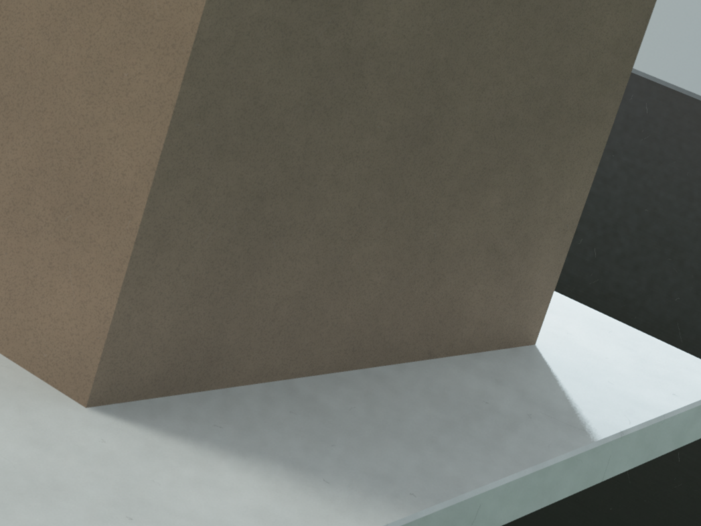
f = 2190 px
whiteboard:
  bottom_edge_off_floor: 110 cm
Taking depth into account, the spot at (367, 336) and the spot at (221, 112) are 21 cm apart.
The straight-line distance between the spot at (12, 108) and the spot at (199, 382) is 15.6 cm.
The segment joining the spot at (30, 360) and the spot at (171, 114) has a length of 14 cm.
